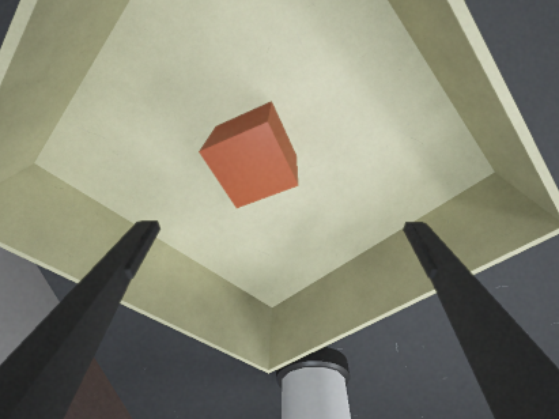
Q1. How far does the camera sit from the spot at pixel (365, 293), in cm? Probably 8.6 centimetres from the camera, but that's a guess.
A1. 20.7

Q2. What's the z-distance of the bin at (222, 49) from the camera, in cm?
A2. 14.4

